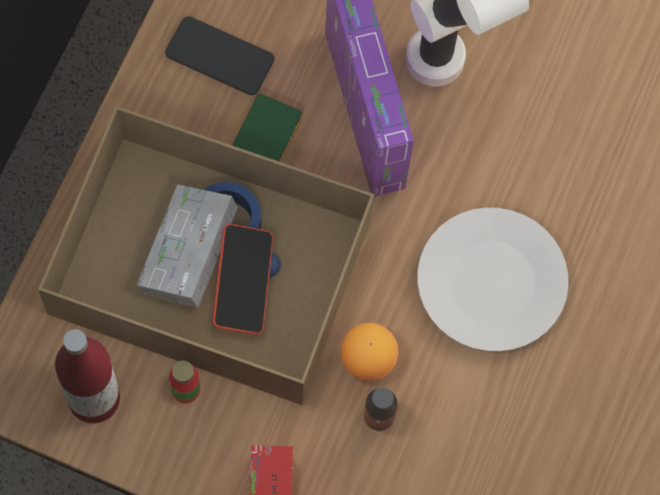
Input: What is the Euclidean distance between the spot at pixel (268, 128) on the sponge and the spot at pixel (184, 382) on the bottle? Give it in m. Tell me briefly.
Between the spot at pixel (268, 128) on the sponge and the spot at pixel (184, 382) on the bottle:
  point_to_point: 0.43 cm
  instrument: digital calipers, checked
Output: That 0.43 cm doesn't fit this picture. I'd estimate 0.43 m.
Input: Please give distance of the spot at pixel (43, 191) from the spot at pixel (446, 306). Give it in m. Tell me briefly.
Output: Roughly 1.14 m in a straight line.
